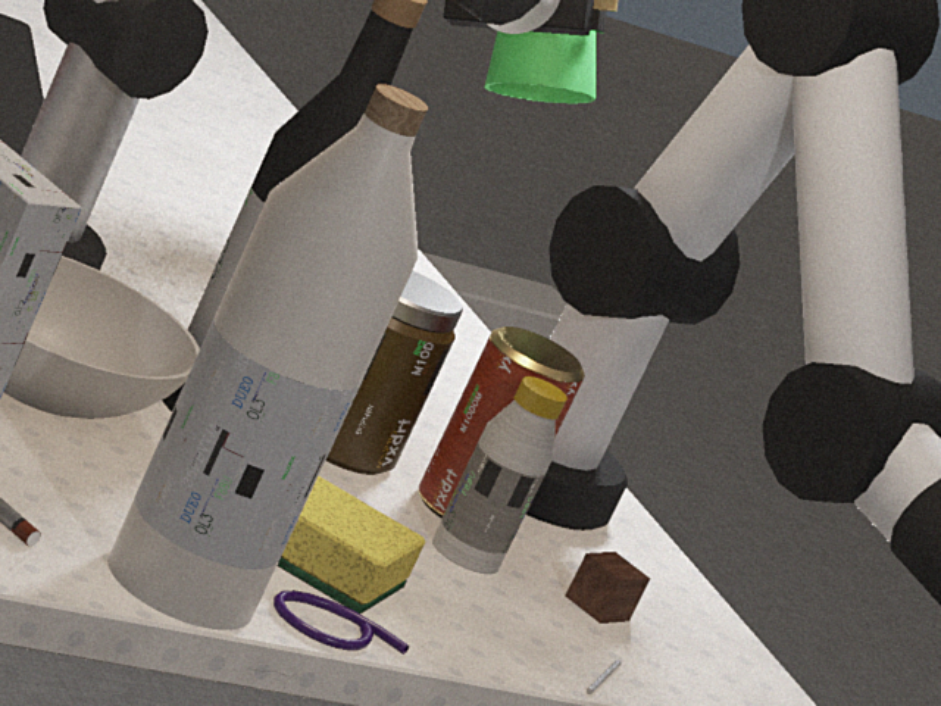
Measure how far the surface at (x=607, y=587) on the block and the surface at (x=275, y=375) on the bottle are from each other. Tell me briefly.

1.3 ft or so.

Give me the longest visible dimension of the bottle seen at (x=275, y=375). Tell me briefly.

About 1 ft.

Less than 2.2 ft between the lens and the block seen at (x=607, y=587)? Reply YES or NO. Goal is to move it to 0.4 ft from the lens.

NO

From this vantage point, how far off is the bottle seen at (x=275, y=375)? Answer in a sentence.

I'd say 6.2 ft.

